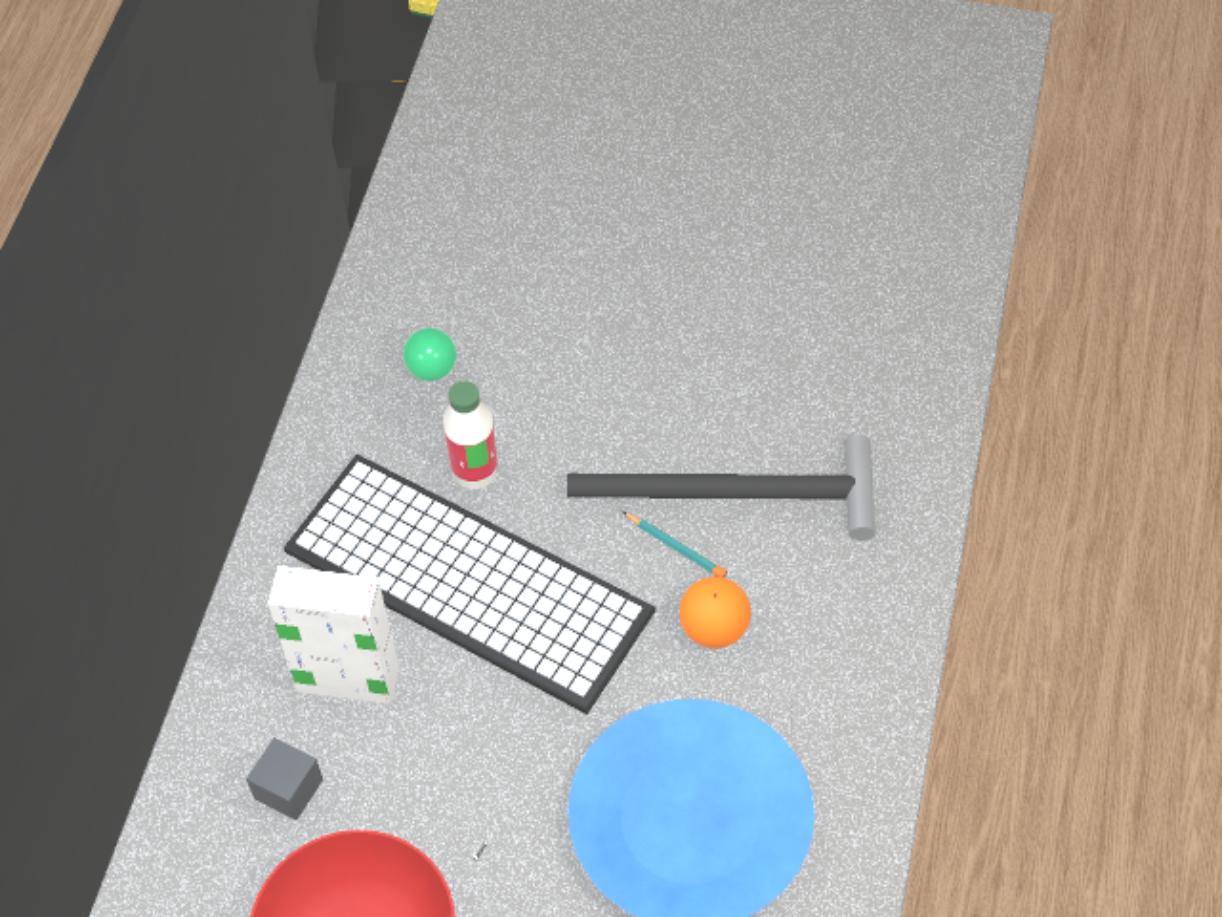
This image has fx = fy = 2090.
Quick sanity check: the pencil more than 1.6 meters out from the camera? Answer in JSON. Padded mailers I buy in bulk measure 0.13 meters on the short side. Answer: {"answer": true}
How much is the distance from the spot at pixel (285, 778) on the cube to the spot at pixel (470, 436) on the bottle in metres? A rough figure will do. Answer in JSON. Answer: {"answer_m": 0.4}
